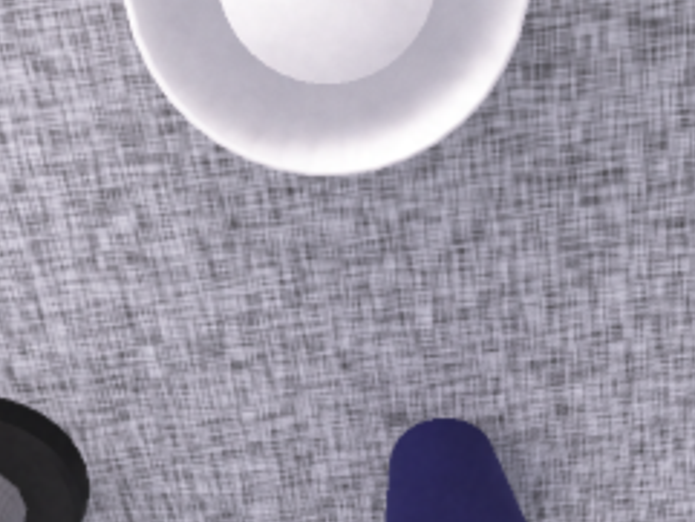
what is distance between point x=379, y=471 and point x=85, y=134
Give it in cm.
About 19.5 cm.
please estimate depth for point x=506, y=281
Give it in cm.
About 44.6 cm.
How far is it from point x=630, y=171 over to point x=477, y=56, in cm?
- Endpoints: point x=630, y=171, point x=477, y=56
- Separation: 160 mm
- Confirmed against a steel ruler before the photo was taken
16 cm.
